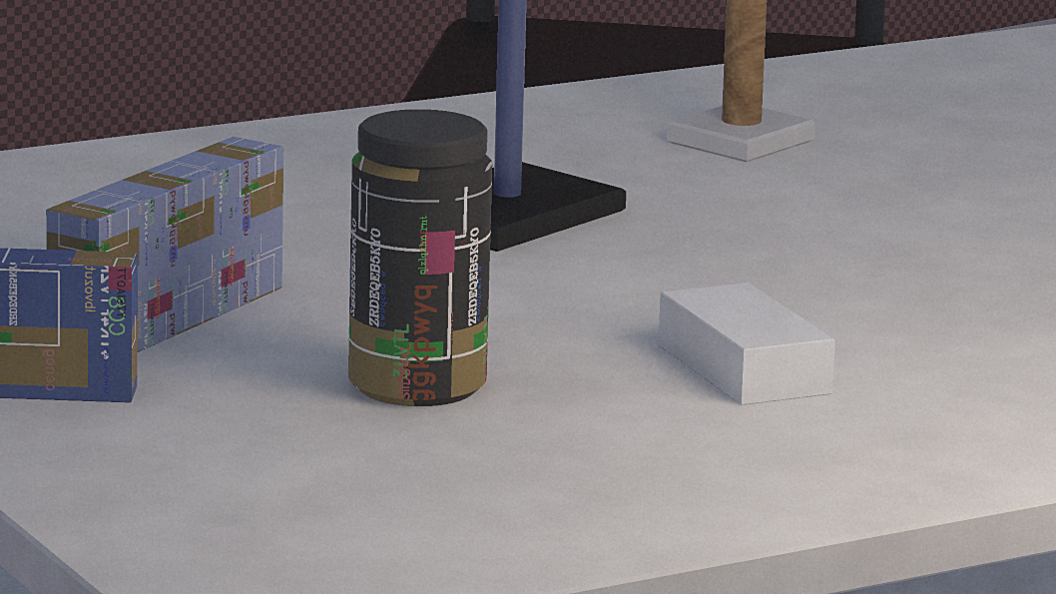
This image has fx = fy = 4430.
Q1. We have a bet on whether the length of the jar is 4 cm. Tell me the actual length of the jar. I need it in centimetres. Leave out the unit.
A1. 16

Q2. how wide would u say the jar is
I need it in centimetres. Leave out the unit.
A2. 7

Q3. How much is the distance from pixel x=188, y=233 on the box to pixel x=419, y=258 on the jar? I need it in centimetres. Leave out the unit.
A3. 18

